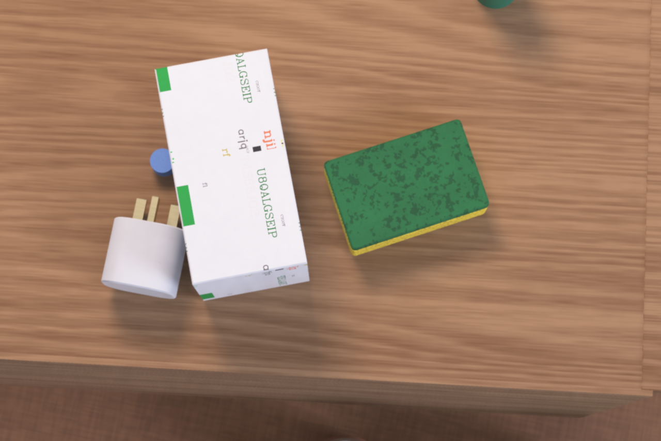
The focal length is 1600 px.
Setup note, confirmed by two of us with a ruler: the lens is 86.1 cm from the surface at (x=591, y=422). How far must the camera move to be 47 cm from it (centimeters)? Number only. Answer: 39.1
